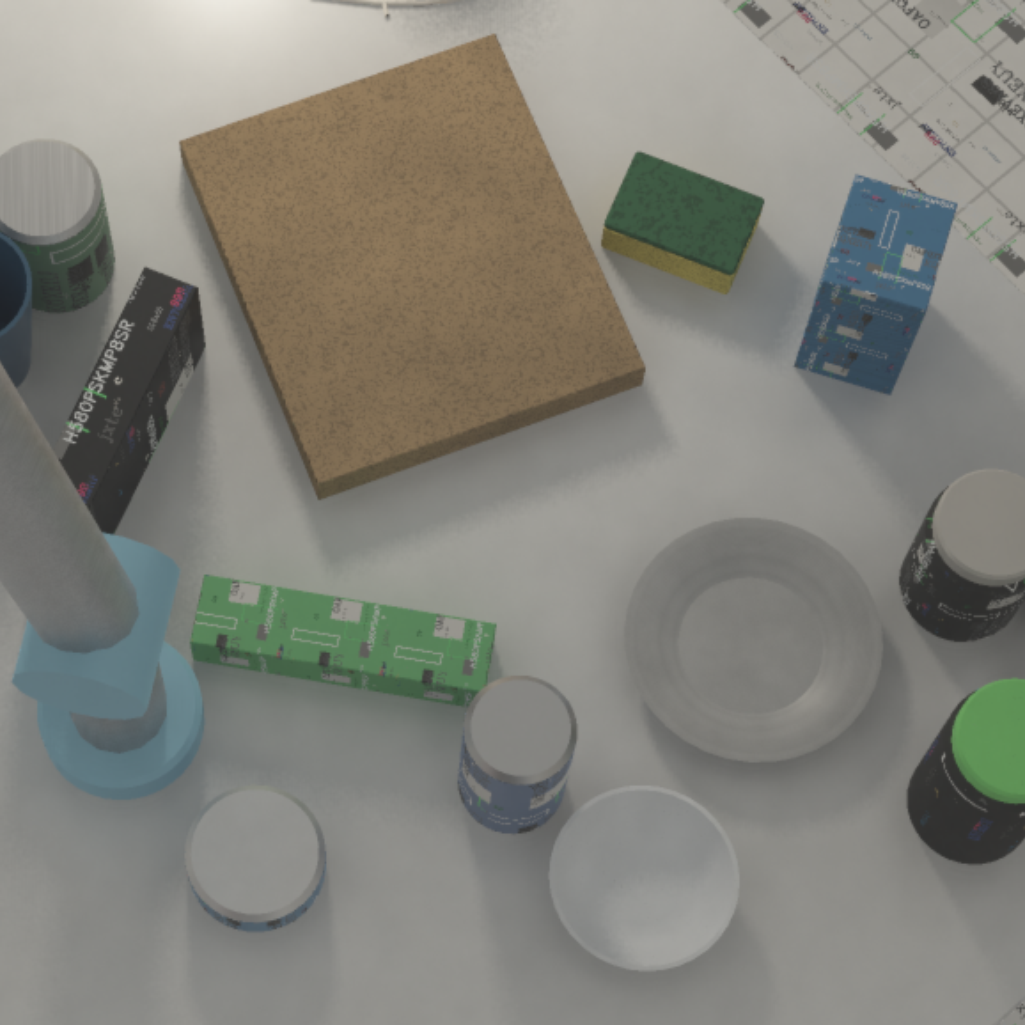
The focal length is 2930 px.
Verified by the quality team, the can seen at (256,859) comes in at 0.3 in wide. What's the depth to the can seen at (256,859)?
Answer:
5.8 feet
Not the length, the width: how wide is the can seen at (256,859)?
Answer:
About 0.3 feet, going by the photo. Is 0.3 in a typo?
